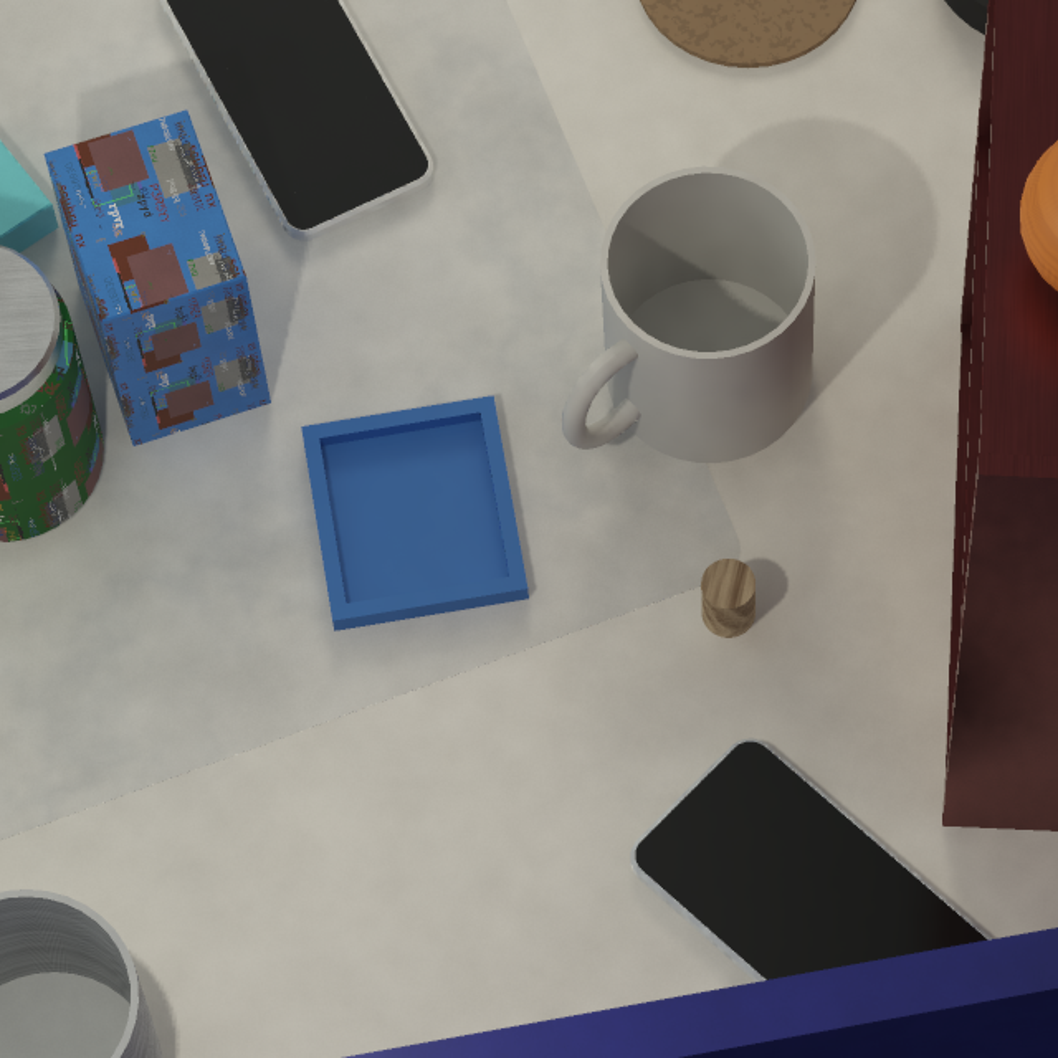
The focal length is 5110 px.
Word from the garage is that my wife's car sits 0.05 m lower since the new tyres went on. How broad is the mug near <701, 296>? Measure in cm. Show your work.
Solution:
Depth: about 208.0 cm
Edge pixels: (602, 302), (812, 327)
Size in the image = sqrt((812 - 602)^2 + (327 - 302)^2) = 211 px
Actual size = depth * size in the image / focal length = 208.0 * 211 / 5110 = 8.6 cm
